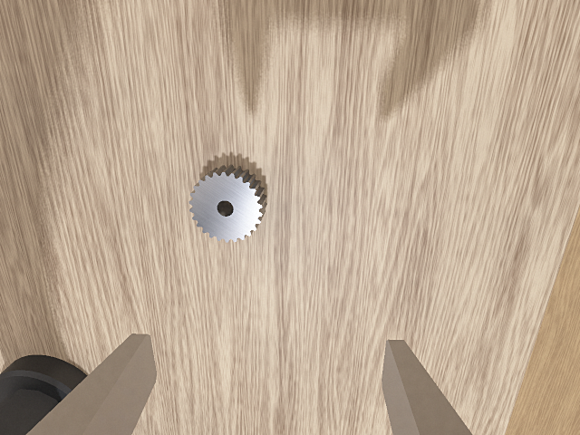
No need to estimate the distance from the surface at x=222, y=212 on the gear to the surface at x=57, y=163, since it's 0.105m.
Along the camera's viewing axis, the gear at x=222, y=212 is 0.202m out.
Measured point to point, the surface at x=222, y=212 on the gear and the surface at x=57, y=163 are 0.105m apart.
